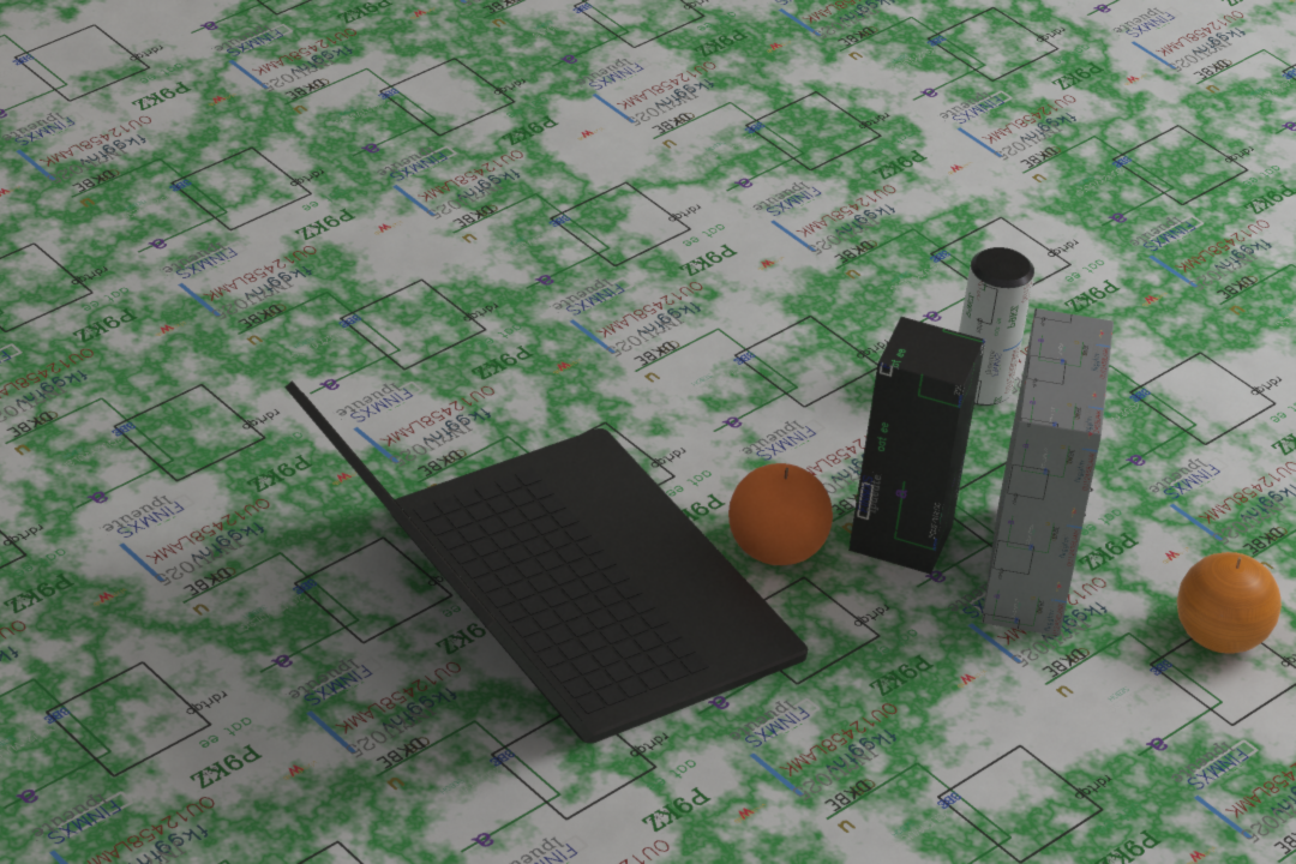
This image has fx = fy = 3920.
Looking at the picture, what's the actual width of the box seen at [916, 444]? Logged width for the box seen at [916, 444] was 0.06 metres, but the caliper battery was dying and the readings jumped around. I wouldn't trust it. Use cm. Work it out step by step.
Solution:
Distance from the camera ≈ 307.7 cm
Endpoints: (867, 436), (965, 454)
Apparent size = √((965 - 867)² + (454 - 436)²) = 100 px
True size = distance from the camera · apparent size / focal length = 307.7 · 100 / 3920 = 7.8 cm
